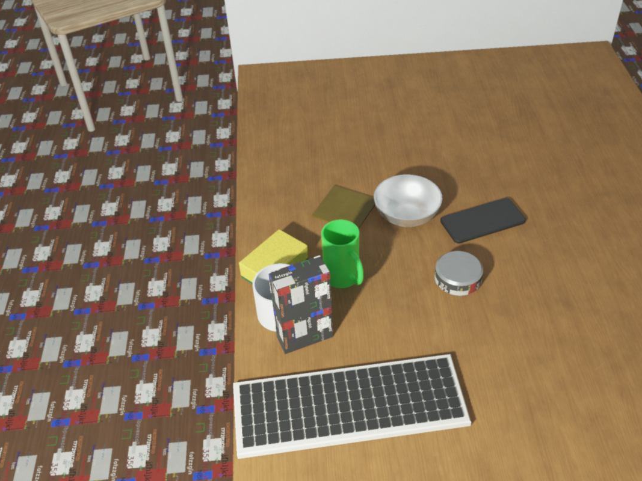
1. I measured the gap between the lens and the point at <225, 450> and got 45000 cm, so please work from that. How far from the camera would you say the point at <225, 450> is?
It looks closer to 205 cm, so I'd double-check that 45000 cm.
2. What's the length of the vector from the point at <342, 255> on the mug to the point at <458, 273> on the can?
21.1 cm
